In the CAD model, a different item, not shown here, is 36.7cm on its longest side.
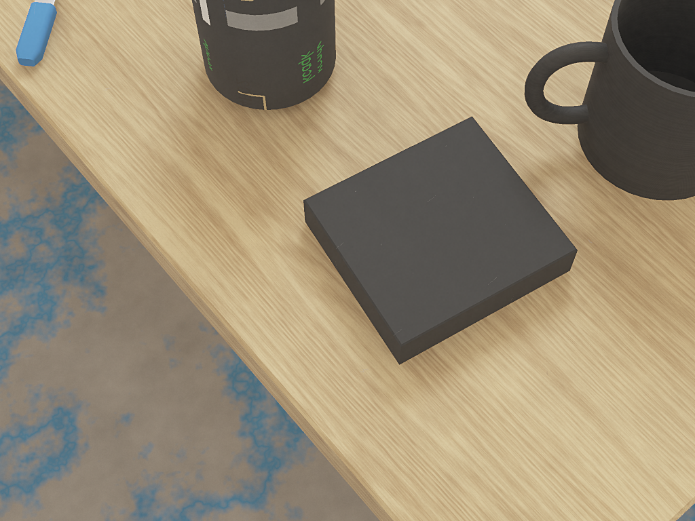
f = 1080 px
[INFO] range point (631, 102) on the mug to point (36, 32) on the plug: 33.8cm
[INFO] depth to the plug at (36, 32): 62.5cm
